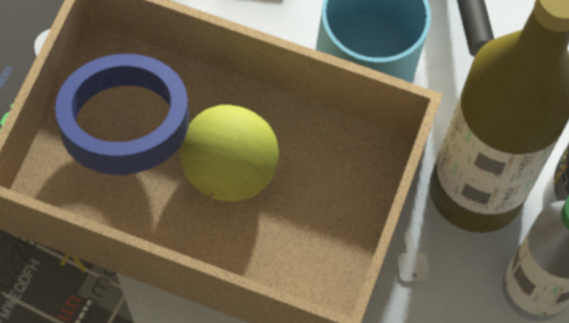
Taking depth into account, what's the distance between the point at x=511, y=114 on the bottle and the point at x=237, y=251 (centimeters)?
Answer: 26 centimeters
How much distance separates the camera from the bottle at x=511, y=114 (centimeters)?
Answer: 100 centimeters
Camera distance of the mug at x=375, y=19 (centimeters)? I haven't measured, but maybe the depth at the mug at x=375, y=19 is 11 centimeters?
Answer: 124 centimeters
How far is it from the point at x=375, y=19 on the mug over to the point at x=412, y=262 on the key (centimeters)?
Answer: 21 centimeters
